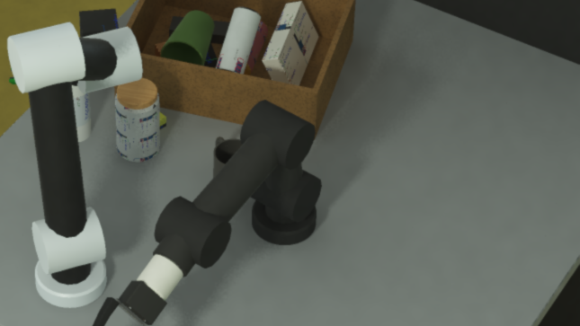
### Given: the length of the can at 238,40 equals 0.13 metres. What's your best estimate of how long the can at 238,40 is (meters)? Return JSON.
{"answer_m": 0.13}

